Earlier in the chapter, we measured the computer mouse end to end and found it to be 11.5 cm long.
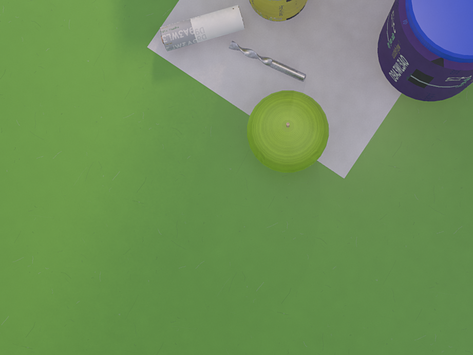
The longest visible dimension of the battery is 7 cm.
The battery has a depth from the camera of 61.6 cm.
